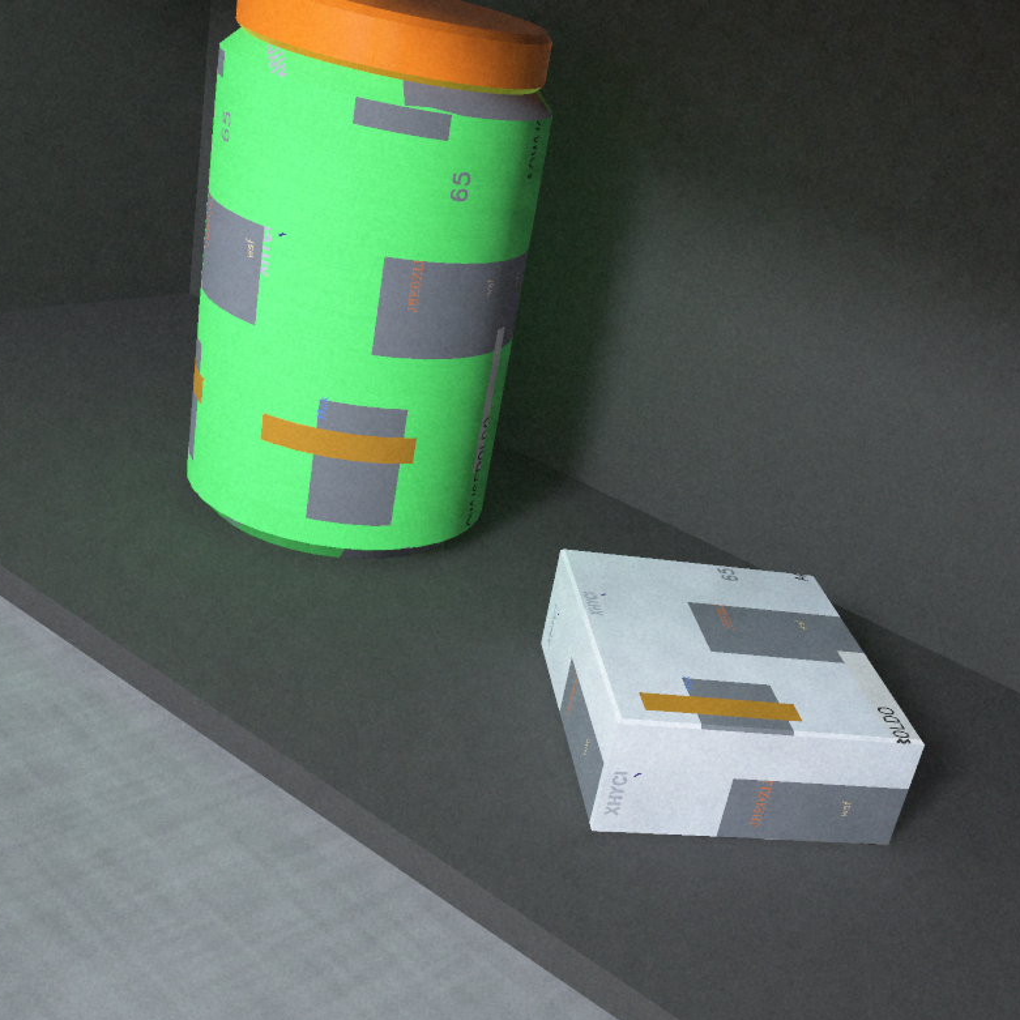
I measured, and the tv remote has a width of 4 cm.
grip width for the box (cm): 8
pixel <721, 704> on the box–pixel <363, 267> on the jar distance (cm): 15
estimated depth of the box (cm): 30
